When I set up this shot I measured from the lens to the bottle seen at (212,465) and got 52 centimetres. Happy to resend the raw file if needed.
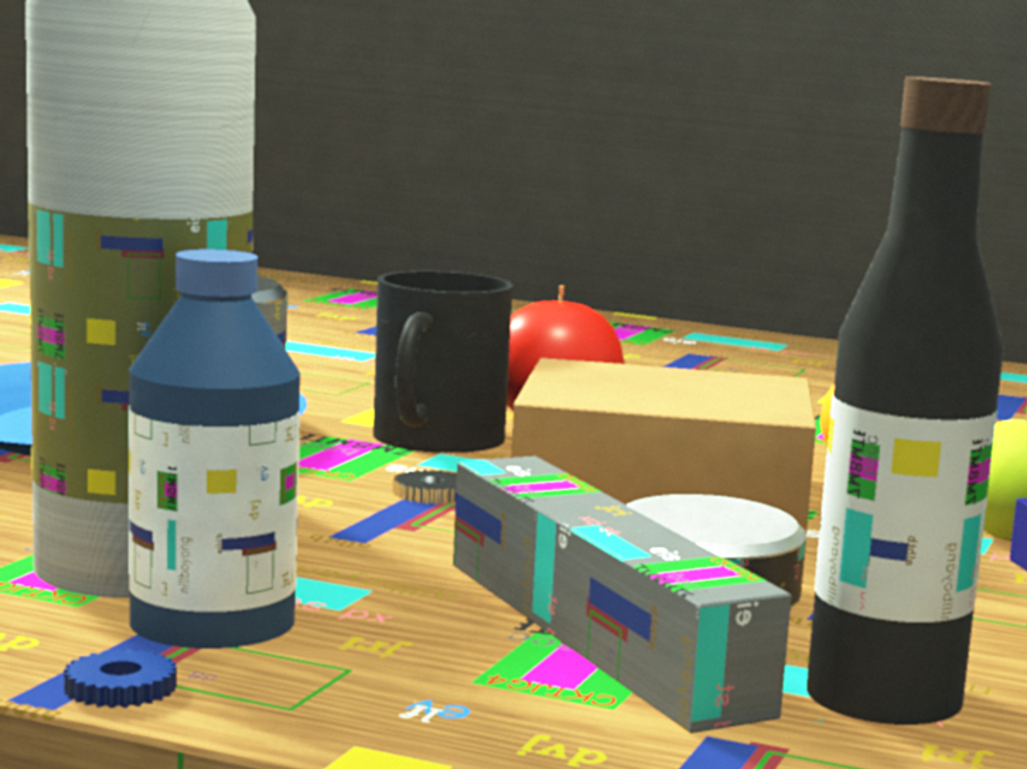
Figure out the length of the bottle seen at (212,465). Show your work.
Distance from the camera = 52.0 cm (given)
Opposite edges: (214, 250), (214, 648)
Span in the image = 648 - 250 = 398 px
Focal length ≈ 1850 px
Actual span = distance from the camera × span in the image / focal length = 52.0 × 398 / 1850 = 11.2 cm
